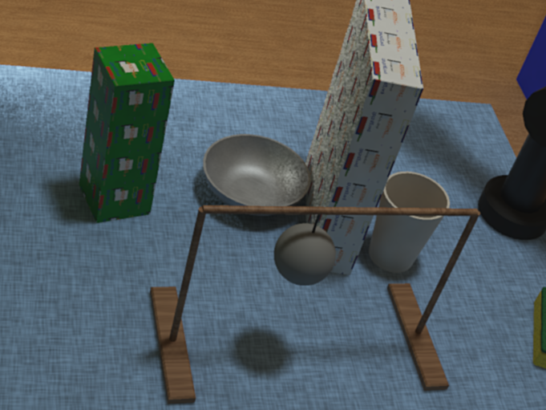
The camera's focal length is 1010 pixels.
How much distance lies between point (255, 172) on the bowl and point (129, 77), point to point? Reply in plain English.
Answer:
Estimated: 12 inches.
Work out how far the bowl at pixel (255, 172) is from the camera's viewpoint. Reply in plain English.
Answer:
It's about 55 inches away.
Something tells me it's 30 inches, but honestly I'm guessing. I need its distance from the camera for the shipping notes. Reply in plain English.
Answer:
55 inches, roughly.
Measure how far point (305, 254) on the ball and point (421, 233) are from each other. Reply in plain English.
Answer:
Straight line: 10 inches.
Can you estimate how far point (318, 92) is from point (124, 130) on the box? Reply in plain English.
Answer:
The distance is about 18 inches.
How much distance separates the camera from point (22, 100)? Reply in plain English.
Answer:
Looks like 55 inches.
